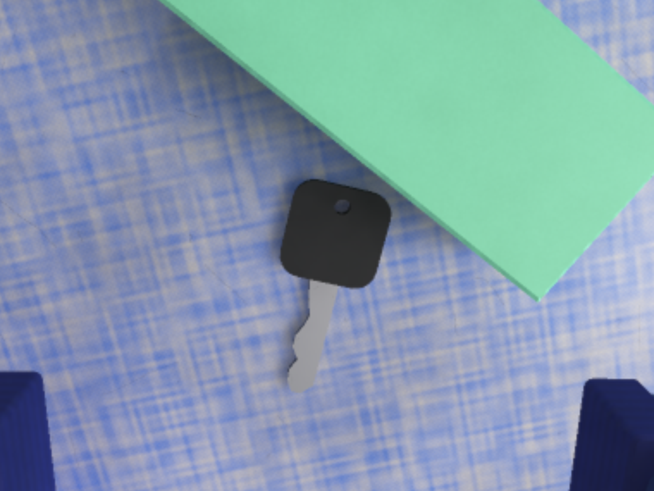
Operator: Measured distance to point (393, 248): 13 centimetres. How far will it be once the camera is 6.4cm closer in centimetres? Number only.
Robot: 6.6
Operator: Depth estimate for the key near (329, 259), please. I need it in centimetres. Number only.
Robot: 12.7
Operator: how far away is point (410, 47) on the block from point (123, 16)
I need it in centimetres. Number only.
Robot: 5.8
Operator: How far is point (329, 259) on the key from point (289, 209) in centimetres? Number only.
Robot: 1.3
